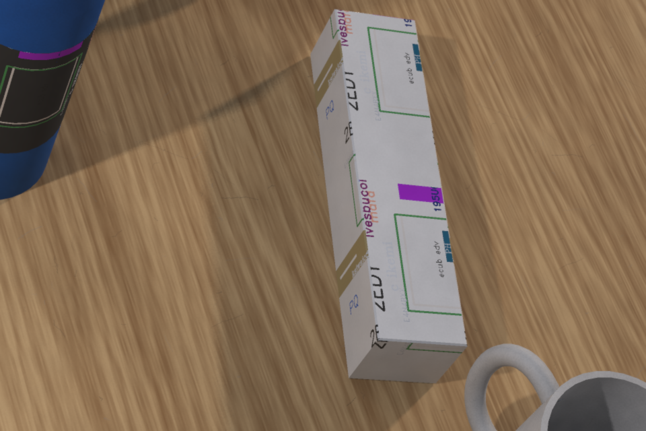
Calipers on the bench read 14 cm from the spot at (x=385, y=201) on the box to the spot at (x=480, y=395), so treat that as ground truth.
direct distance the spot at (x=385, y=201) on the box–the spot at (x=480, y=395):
14 cm
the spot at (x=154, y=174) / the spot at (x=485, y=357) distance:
25 cm
